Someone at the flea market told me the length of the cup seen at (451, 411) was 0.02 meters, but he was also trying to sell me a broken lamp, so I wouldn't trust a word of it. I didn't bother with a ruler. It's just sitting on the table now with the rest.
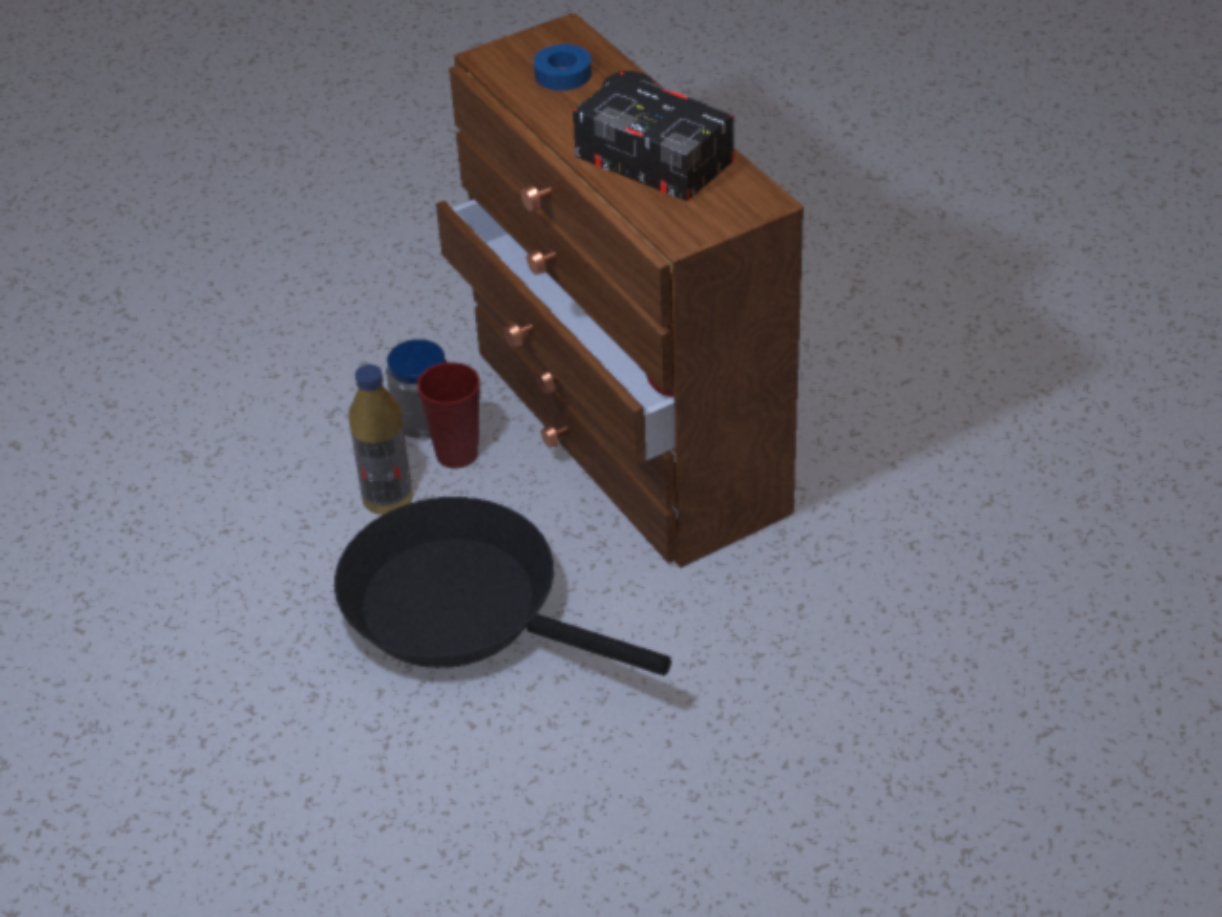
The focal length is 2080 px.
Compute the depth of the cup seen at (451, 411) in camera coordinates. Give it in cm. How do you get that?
Real size ≈ 12.1 cm
Opposite edges: (447, 363), (447, 467)
Size in the image = 467 - 363 = 104 px
Depth = focal length * real size / size in the image = 2080 * 12.1 / 104 = 242.0 cm
